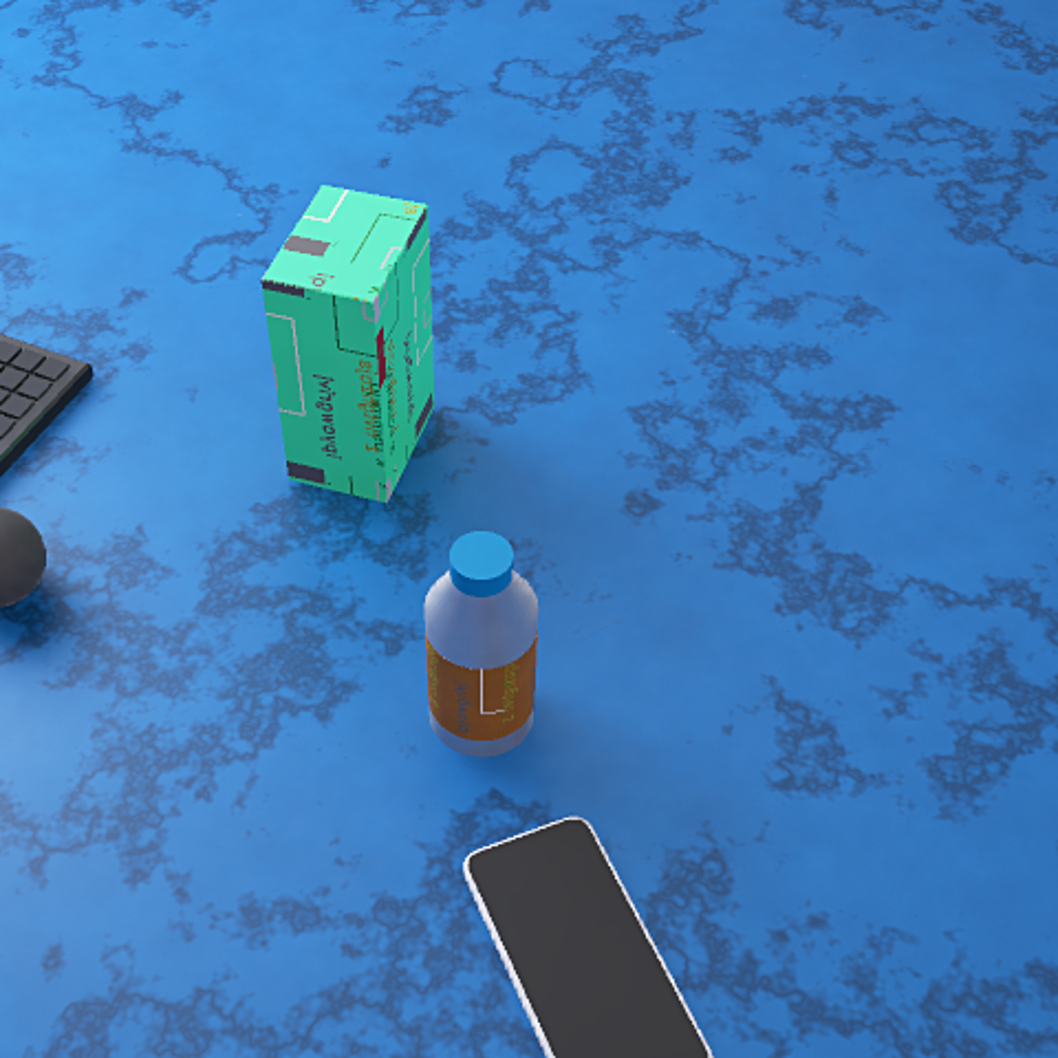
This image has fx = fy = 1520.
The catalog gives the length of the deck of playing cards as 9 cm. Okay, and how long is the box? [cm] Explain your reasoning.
Distance from the camera ~ 88.2 cm
Edges: (343, 189), (353, 494)
Apparent size = sqrt((353 - 343)**2 + (494 - 189)**2) = 305 px
Actual size = distance from the camera * apparent size / focal length = 88.2 * 305 / 1520 = 17.7 cm
